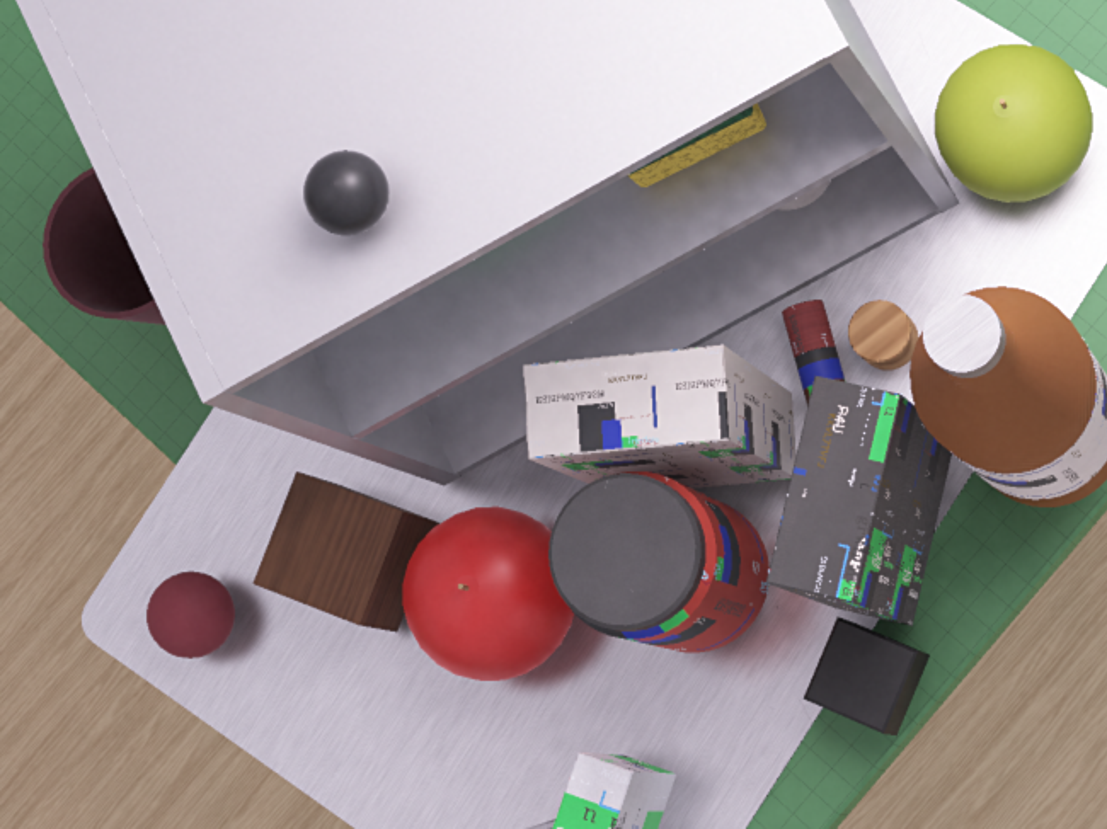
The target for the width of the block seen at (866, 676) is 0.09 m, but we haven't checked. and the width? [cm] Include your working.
Depth: about 141.6 cm
Edge pixels: (821, 658), (912, 696)
Apparent size = sqrt((912 - 821)^2 + (696 - 658)^2) = 99 px
Focal length: about 3040 px
Actual size = depth * apparent size / focal length = 141.6 * 99 / 3040 = 4.6 cm
